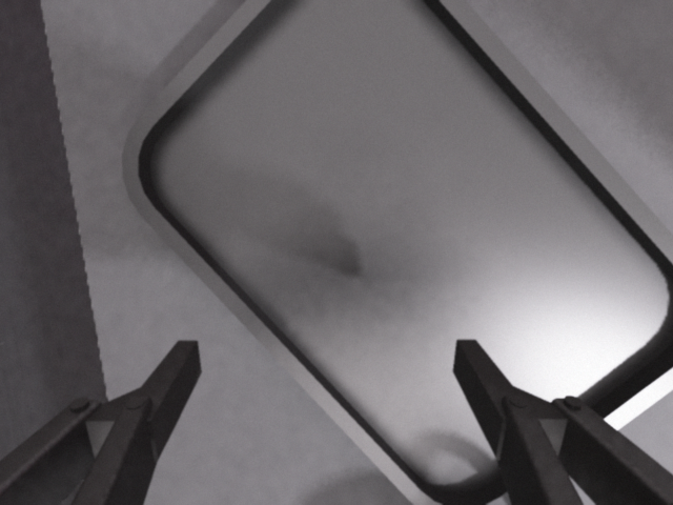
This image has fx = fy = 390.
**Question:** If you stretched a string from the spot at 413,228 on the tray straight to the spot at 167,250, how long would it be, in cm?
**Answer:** 12.5 cm

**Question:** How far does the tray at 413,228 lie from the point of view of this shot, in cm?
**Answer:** 18.9 cm

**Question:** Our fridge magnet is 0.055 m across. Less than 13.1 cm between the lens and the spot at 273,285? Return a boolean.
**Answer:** False

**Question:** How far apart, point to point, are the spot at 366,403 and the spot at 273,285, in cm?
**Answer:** 7.7 cm

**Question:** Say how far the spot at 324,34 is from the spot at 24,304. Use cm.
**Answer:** 53.5 cm

